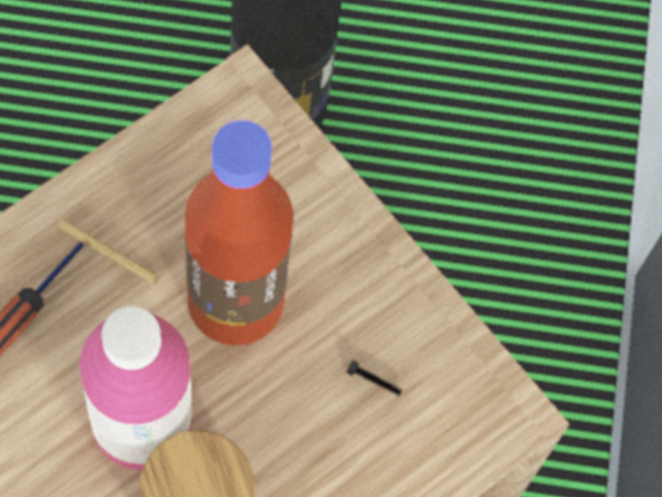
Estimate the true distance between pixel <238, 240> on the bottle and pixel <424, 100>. About 28 in, straight-line.
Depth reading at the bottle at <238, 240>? Roughly 39.2 in.
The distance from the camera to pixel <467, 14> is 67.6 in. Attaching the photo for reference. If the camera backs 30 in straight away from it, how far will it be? That comes to 97.6 in.
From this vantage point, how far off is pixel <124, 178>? 46.4 in from the camera.
